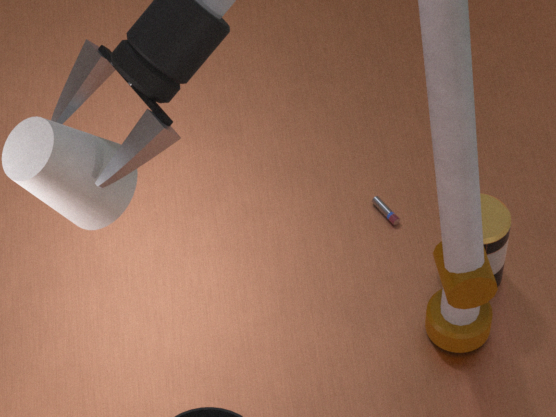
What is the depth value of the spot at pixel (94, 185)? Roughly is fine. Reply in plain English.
In camera coordinates, the spot at pixel (94, 185) has a depth of 1.3 meters.
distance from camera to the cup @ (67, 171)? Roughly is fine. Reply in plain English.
The camera sees the cup @ (67, 171) at a depth of 1.3 meters.
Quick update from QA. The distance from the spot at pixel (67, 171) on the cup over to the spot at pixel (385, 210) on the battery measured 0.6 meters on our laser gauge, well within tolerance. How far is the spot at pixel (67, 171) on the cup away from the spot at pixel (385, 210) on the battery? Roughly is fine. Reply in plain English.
Measured in 3D, the distance from the spot at pixel (67, 171) on the cup to the spot at pixel (385, 210) on the battery is 0.6 meters.
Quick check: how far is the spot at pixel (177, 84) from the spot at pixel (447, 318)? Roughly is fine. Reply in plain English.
Measured point to point, the spot at pixel (177, 84) and the spot at pixel (447, 318) are 0.5 meters apart.
